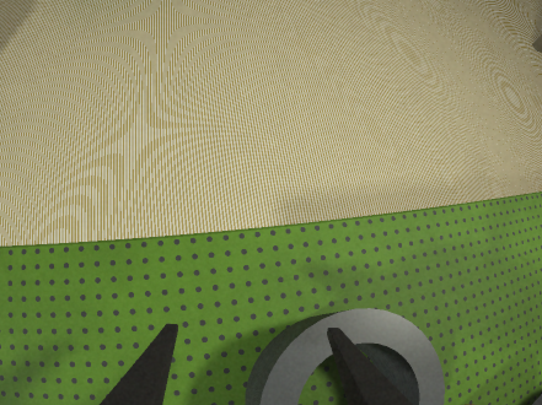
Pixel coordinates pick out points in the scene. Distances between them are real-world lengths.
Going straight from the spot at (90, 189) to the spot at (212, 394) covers 1.09 metres.
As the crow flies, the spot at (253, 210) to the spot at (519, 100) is 1.87 metres.
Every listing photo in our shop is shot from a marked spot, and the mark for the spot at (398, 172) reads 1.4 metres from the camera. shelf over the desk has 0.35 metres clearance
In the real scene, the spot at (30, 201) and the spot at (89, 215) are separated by 0.24 metres, point to point.
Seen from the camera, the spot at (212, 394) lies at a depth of 0.2 metres.
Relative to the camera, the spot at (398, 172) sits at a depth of 1.4 metres.
